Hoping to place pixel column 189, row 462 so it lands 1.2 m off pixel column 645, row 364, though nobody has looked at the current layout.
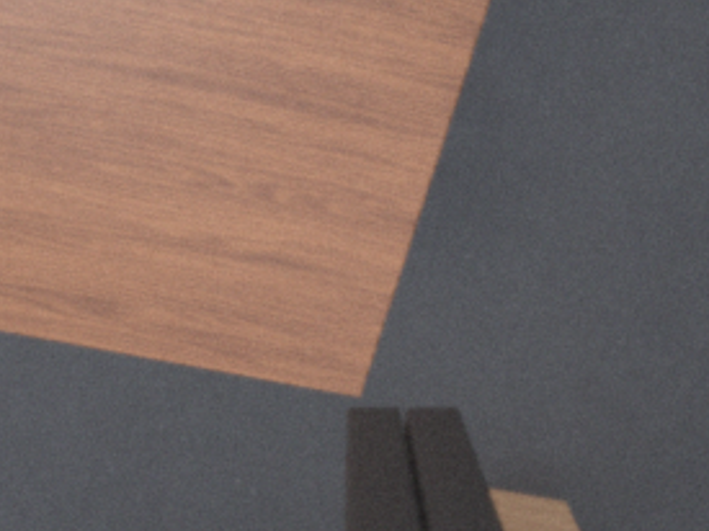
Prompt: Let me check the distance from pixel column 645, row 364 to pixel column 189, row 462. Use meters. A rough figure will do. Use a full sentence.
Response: Pixel column 645, row 364 and pixel column 189, row 462 are 0.99 m apart.

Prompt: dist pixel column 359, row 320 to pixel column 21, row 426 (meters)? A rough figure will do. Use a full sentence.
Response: The direct distance between pixel column 359, row 320 and pixel column 21, row 426 works out to 1.25 m.

